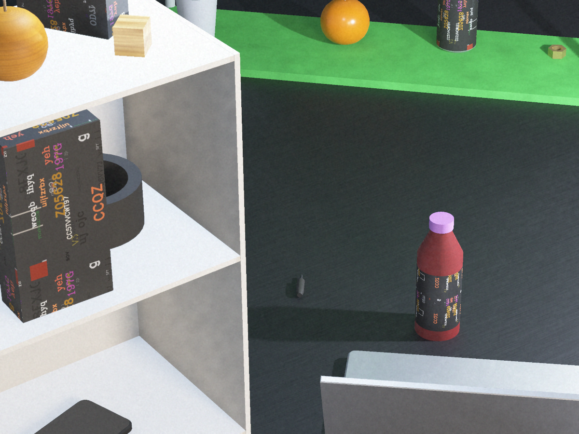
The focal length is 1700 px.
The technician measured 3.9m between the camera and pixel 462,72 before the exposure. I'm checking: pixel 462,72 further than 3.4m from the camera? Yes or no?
yes
